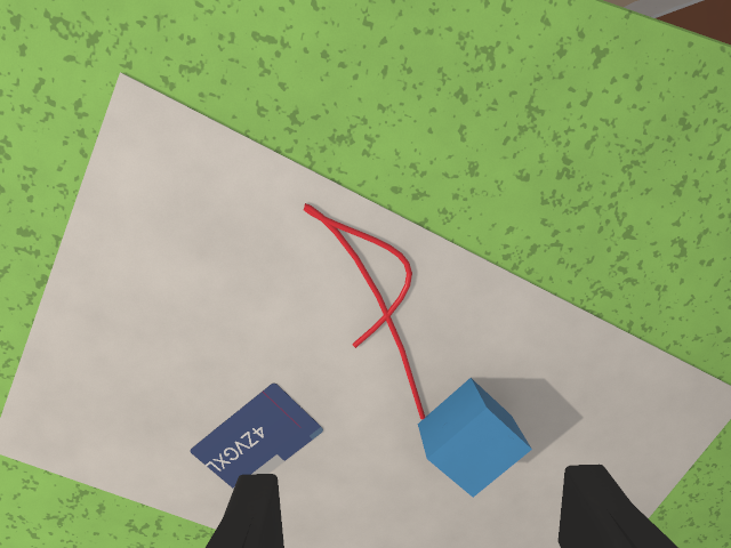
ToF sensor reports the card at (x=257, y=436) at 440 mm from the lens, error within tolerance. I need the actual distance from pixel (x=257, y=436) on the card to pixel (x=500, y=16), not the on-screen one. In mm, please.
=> It comes to 416 mm.
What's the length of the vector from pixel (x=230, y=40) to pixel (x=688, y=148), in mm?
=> 379 mm
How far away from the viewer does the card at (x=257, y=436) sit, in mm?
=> That's given as 440 mm.
